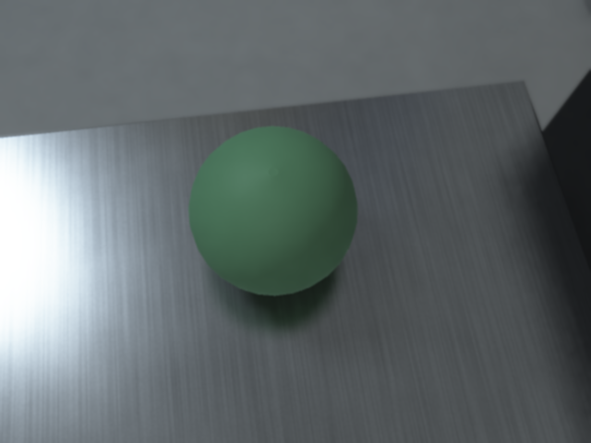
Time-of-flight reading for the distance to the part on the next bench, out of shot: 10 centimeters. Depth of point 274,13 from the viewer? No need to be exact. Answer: 143 centimeters
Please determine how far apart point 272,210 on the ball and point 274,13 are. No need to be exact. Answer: 134 centimeters
